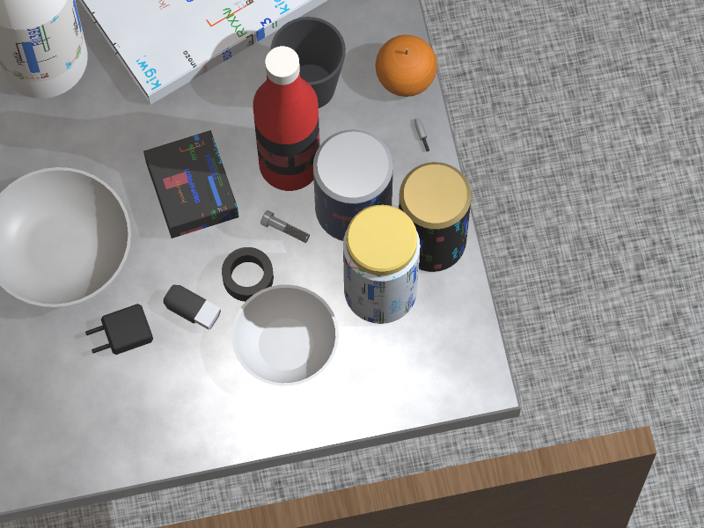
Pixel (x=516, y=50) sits 3.1 metres from the camera.
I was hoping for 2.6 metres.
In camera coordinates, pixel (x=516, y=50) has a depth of 3.1 metres.
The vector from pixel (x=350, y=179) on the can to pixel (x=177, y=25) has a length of 0.3 metres.
